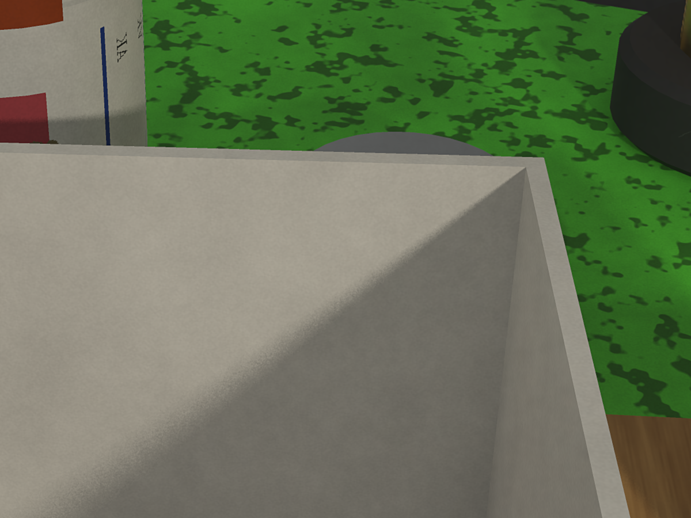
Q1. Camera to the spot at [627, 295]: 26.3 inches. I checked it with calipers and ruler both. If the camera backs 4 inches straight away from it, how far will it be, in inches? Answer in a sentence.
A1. It works out to 30.3 inches.

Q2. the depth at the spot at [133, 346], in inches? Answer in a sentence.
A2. The z-distance from the camera to the spot at [133, 346] is 19 inches.

